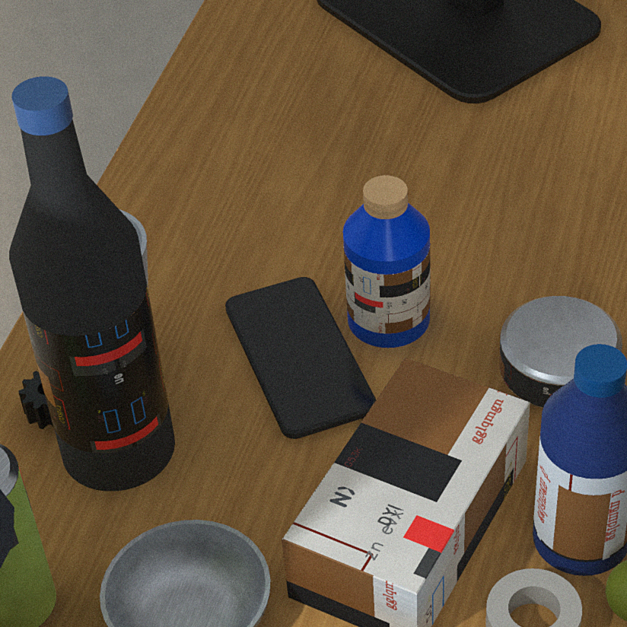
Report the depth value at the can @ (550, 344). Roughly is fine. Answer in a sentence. In camera coordinates, the can @ (550, 344) has a depth of 111 cm.
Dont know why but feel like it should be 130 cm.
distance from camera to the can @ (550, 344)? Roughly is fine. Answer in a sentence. The range from the camera to the can @ (550, 344) is 111 cm.
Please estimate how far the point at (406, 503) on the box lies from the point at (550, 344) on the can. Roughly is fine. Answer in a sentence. The Euclidean distance from the point at (406, 503) on the box to the point at (550, 344) on the can measures 19 cm.
